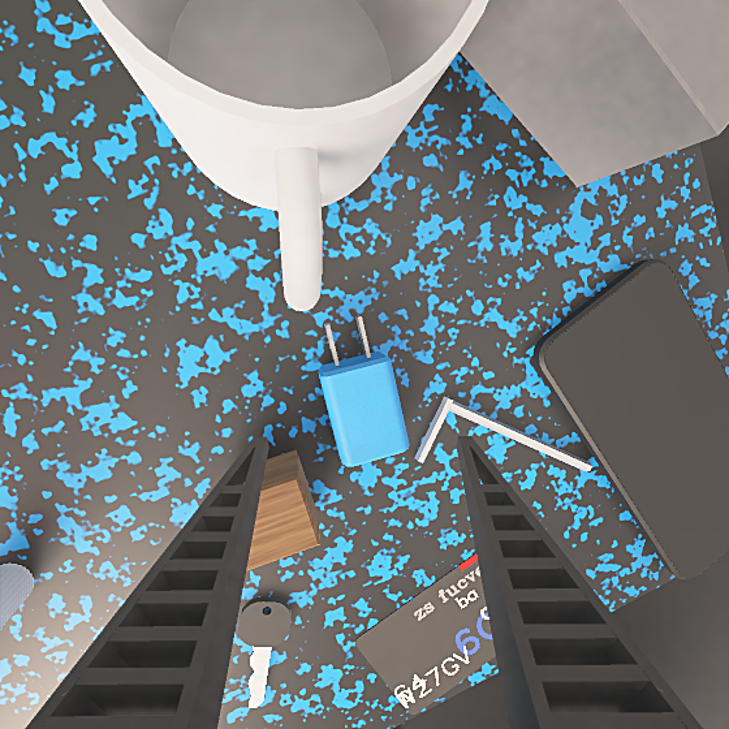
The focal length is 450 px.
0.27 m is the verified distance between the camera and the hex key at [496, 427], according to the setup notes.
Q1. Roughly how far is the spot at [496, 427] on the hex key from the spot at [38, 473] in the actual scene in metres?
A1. 0.254 m

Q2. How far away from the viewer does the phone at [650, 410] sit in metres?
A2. 0.28 m

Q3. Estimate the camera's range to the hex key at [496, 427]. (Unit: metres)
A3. 0.27 m

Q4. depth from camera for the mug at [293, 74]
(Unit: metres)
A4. 0.222 m

